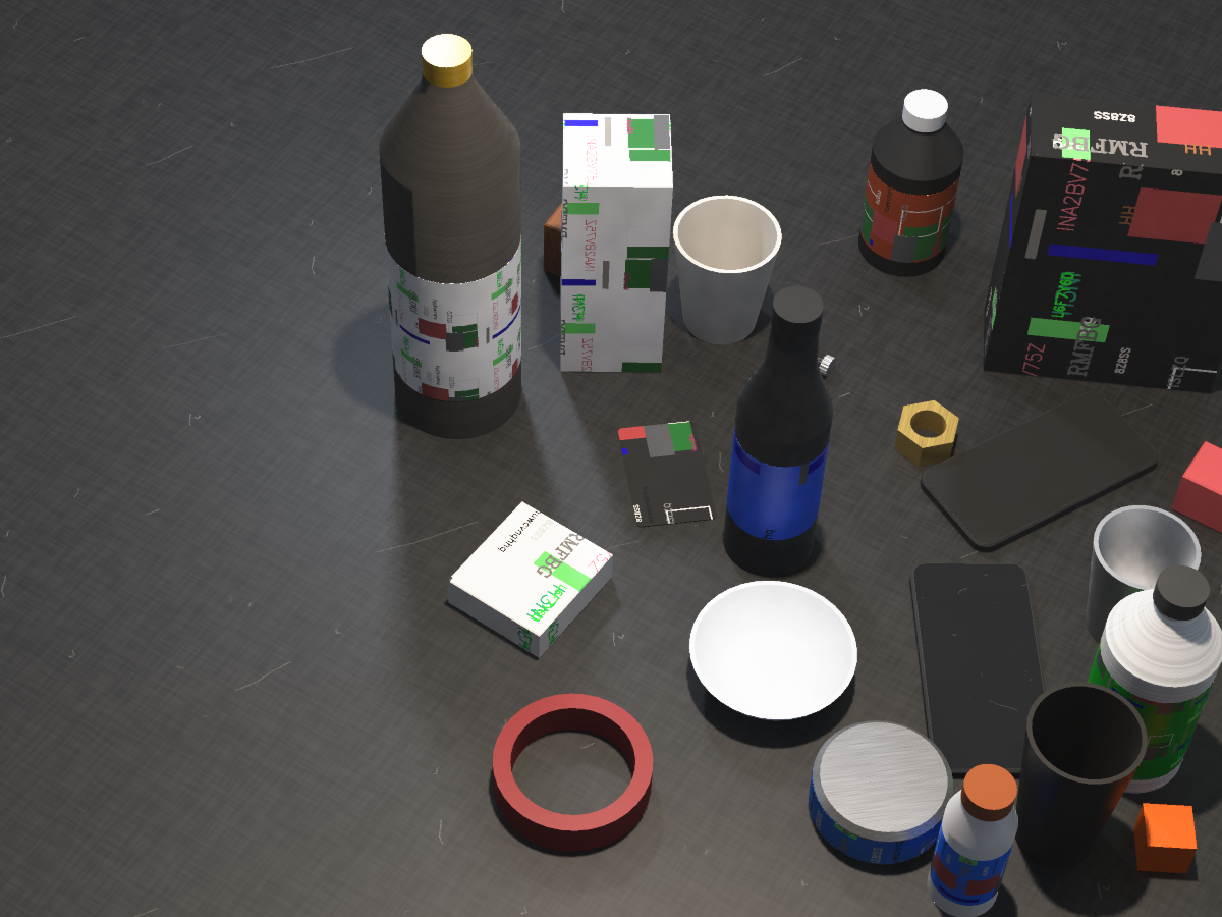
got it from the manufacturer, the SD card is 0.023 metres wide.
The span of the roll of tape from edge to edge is 0.1 metres.
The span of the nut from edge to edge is 0.04 metres.
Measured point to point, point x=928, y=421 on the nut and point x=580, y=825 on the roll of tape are 0.41 metres apart.
